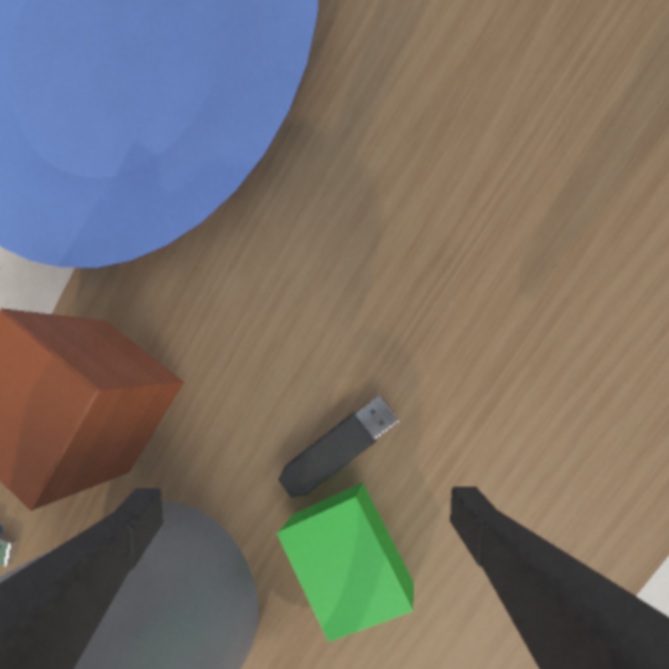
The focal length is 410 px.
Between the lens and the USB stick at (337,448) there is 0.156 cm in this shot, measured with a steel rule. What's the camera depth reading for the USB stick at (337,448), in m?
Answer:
About 0.156 metres, going by the photo. Is 0.156 cm a typo?
